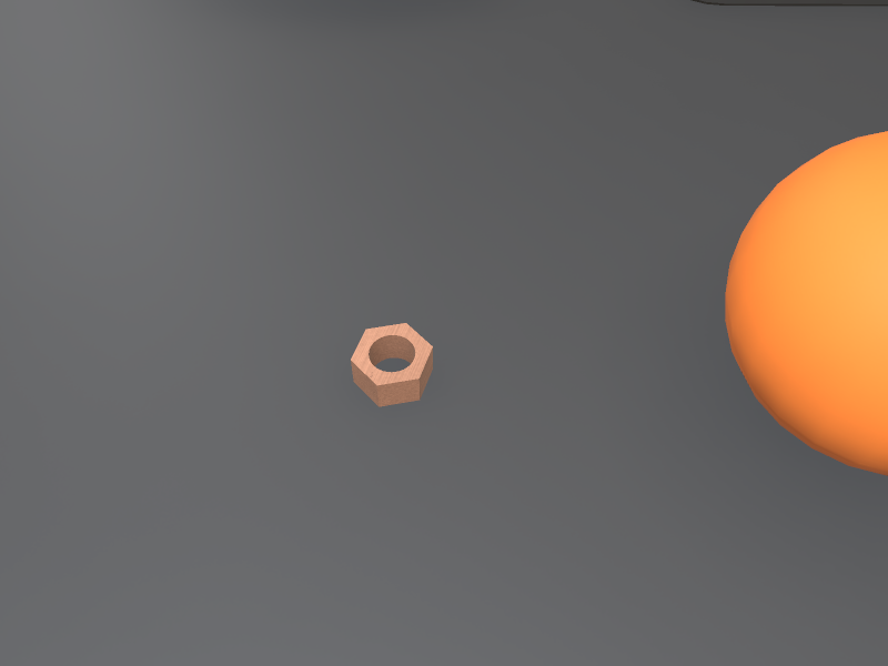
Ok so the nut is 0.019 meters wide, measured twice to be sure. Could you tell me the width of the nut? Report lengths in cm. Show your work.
Actual size ~ 1.9 cm (from the question)
So the width is 1.9 cm.
